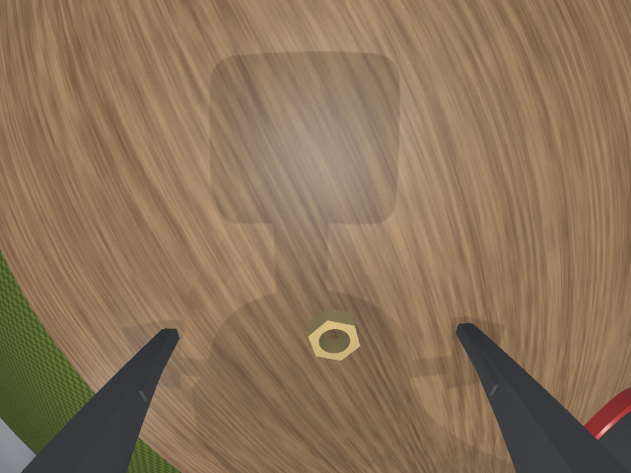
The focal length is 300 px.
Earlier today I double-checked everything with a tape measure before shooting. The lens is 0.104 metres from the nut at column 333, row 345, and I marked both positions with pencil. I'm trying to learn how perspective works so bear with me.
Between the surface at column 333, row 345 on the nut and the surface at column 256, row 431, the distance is 0.073 metres.
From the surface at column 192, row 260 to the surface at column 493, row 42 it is 0.127 metres.
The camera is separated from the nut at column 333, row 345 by 0.104 metres.
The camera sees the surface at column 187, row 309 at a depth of 0.105 metres.
